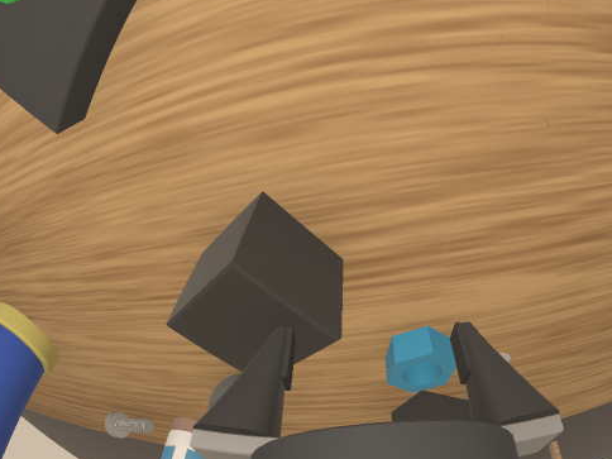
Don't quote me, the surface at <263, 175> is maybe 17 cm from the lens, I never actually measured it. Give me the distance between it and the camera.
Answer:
about 14.7 cm
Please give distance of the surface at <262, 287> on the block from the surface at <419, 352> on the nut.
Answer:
about 11.1 cm
